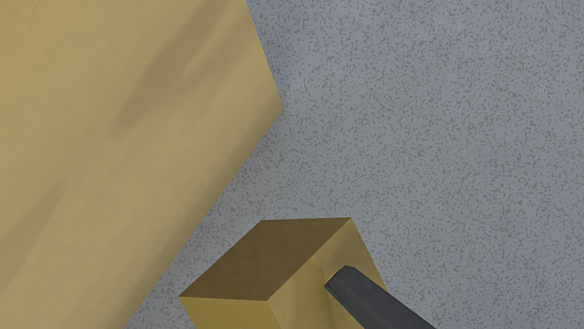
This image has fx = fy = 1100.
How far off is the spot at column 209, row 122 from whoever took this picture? 512 mm
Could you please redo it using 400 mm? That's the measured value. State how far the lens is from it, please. 400 mm
